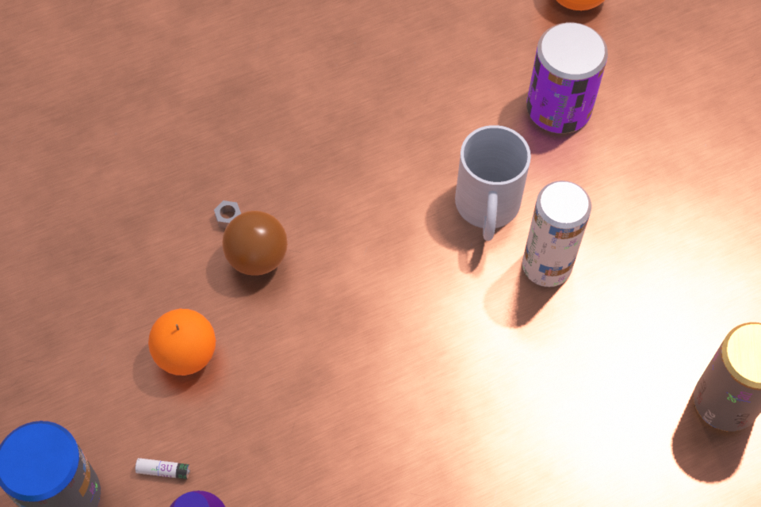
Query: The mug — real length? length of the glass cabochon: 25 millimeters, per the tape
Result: Roughly 111 millimeters.
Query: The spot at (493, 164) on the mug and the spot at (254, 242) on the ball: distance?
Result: Roughly 278 millimeters.
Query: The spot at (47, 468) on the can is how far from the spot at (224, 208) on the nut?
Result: Roughly 360 millimeters.
